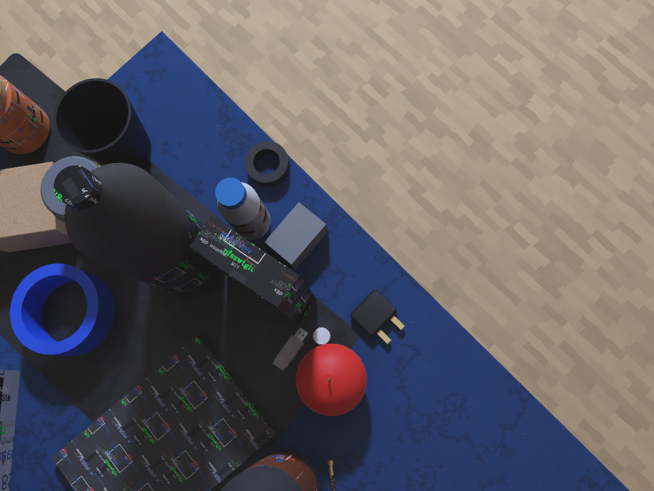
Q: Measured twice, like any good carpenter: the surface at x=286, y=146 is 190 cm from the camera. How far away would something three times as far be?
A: 570 cm
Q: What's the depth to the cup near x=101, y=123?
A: 93.3 cm
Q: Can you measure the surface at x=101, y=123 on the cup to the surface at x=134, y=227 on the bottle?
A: 37.2 cm
